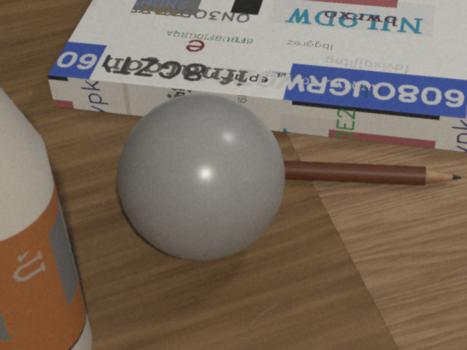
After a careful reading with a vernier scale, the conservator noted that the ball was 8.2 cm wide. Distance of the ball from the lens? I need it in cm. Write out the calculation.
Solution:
Physical size = 8.2 cm (your figure)
Edge pixels: (117, 176), (284, 176)
Apparent size = 284 - 117 = 167 px
Focal length ~ 870 px
Distance from the camera = focal length * physical size / apparent size = 870 * 8.2 / 167 = 42.7 cm
